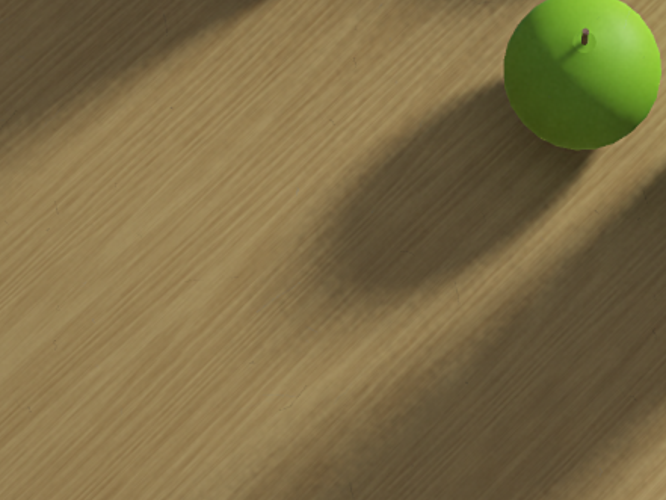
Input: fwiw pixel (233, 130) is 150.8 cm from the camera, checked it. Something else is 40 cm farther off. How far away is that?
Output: 190.8 cm
